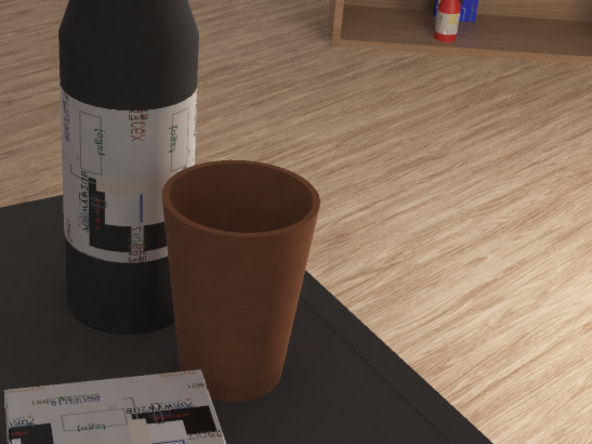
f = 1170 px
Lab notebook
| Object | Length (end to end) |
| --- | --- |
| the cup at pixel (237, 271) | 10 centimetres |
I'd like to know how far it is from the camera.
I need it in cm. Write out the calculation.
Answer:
True size = 10.0 cm (given)
Opposite edges: (241, 160), (241, 401)
Size in pixels = 401 − 160 = 241 px
Distance from the camera = focal length × true size ÷ size in pixels = 1170 × 10.0 ÷ 241 = 48.5 cm
